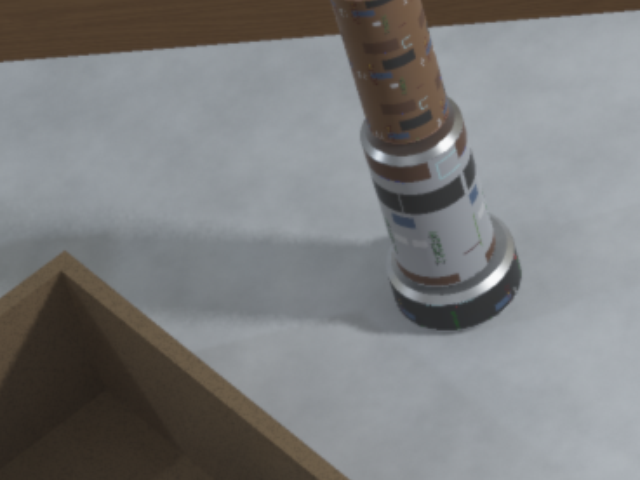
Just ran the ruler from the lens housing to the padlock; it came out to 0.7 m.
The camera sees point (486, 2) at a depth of 4.43 m.
